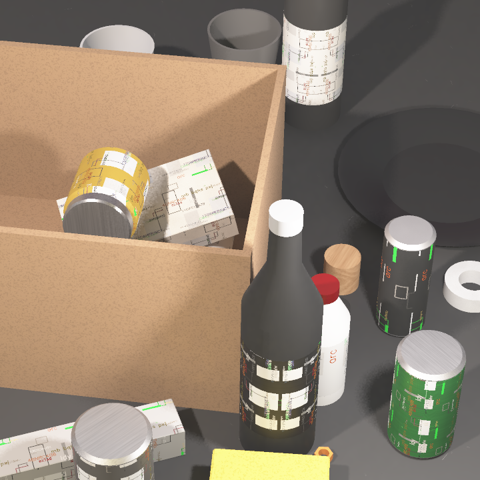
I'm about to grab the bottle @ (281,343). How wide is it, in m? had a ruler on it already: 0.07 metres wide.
0.07 metres.
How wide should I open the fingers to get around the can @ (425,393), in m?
Around 0.06 metres.
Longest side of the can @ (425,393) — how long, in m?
Around 0.12 metres.
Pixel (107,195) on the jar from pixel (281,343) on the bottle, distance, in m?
Around 0.24 metres.
